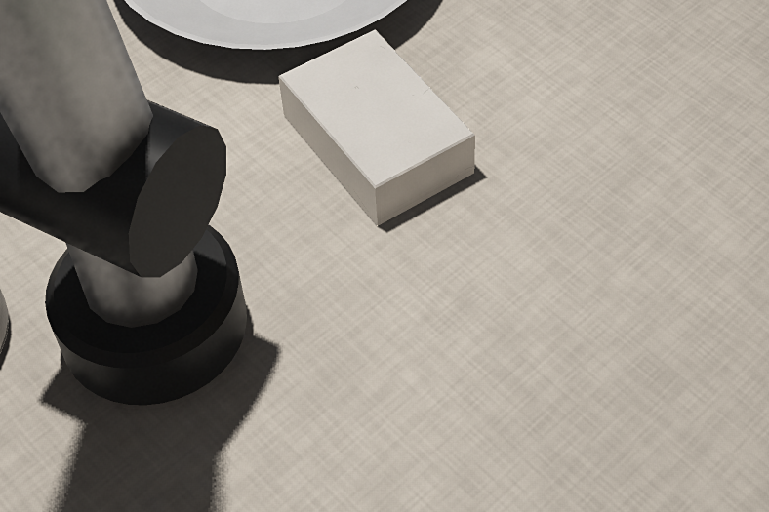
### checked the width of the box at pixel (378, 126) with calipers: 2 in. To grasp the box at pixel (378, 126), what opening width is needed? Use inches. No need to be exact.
2 in

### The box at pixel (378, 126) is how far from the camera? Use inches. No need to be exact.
about 20 in

